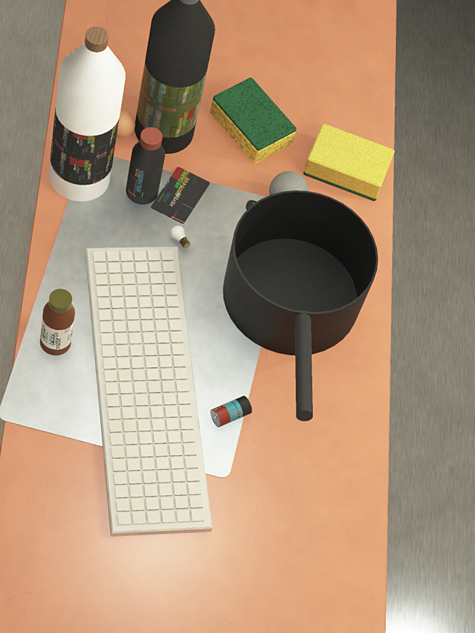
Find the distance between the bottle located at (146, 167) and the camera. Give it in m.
2.52
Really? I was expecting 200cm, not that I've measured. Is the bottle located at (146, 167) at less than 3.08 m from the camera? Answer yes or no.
Yes
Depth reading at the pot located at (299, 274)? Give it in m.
2.57
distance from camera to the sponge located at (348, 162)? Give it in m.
2.64
